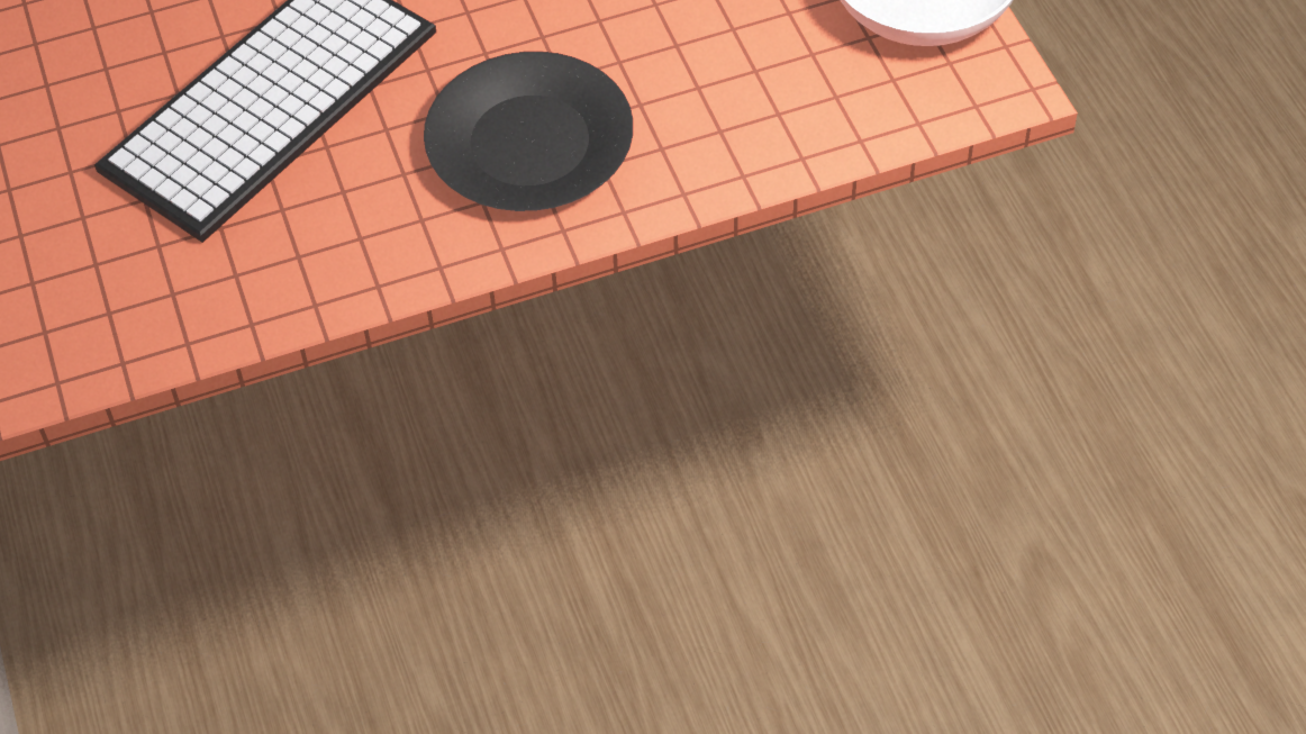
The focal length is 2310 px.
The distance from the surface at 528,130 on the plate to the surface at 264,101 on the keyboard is 0.23 m.
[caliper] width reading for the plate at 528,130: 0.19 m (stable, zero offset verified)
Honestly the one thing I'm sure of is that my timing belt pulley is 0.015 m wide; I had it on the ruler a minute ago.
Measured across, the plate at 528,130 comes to 0.19 m.
